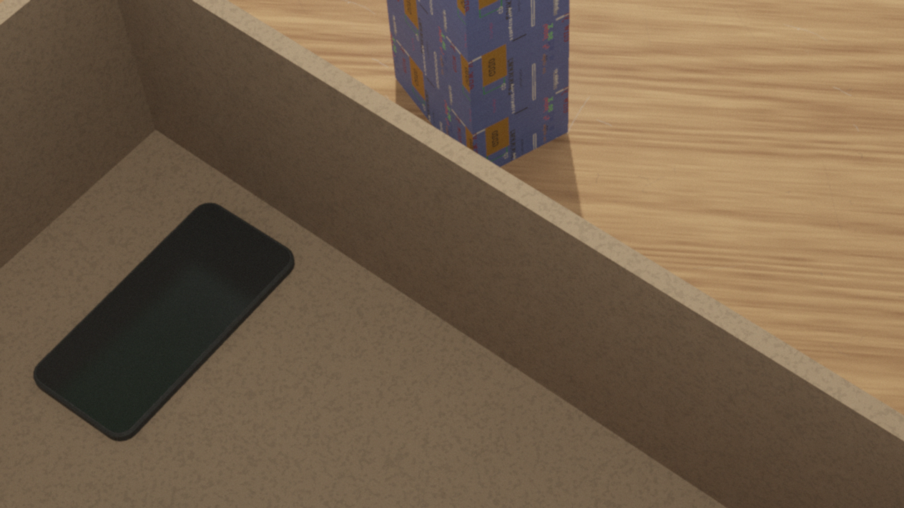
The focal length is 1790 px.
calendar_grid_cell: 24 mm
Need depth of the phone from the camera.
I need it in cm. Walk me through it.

Actual size ≈ 15.7 cm
Edges: (73, 412), (257, 228)
Size in the image = √((257 − 73)² + (412 − 228)²) = 260 px
Distance from the camera = focal length × actual size / size in the image = 1790 × 15.7 / 260 = 108.1 cm
